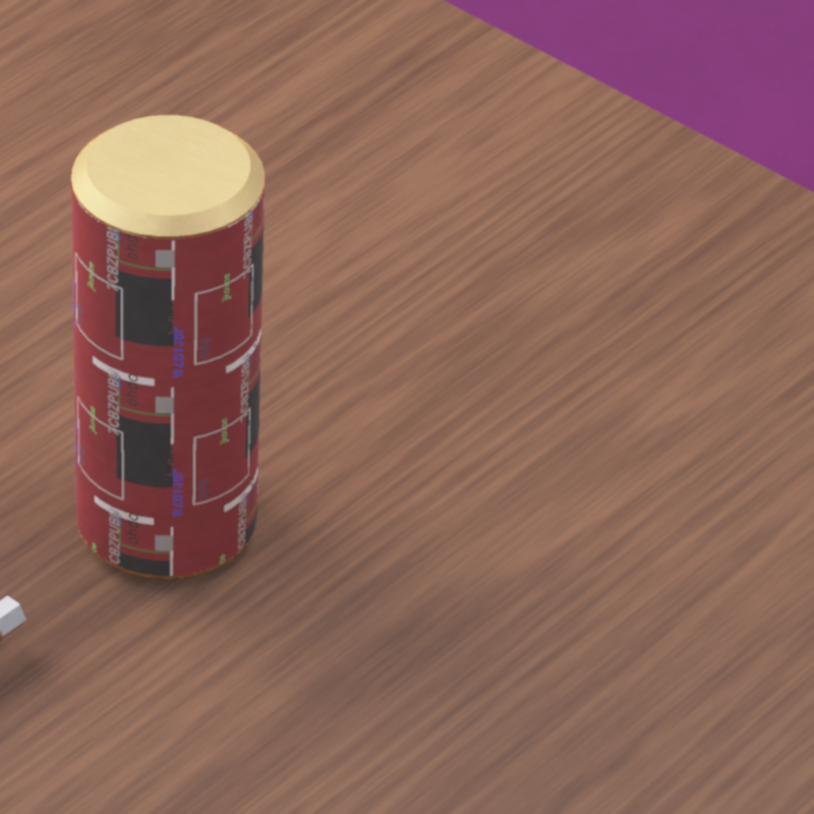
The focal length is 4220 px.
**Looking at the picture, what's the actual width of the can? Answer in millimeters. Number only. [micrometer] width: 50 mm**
50

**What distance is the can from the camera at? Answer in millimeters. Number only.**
1107

